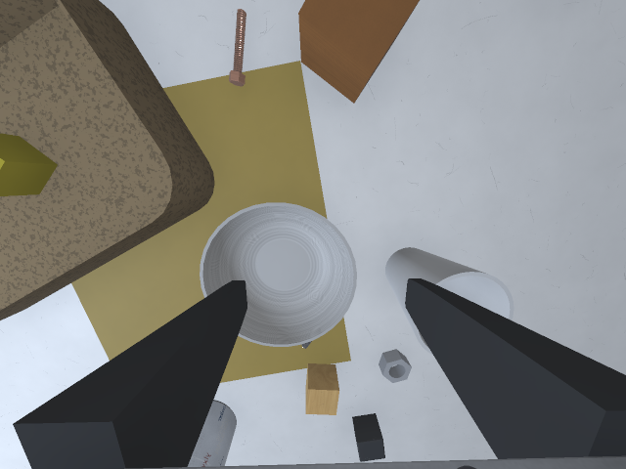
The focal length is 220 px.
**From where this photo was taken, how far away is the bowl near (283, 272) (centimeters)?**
~25 cm

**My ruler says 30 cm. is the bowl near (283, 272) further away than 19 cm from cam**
yes

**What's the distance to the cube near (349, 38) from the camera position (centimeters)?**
~18 cm

